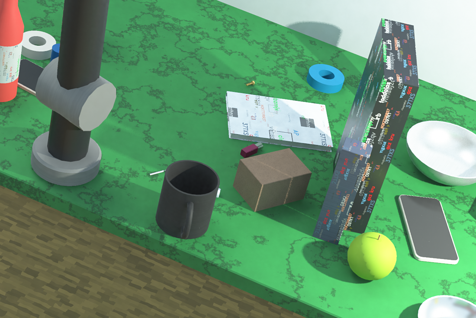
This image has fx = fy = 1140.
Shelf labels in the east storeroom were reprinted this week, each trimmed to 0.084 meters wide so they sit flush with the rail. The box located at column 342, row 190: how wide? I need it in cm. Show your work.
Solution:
Distance: about 179.1 cm
Opposite edges: (329, 186), (355, 195)
Apparent size = sqrt((355 - 329)^2 + (195 - 186)^2) = 28 px
Actual size = distance * apparent size / focal length = 179.1 * 28 / 1140 = 4.4 cm
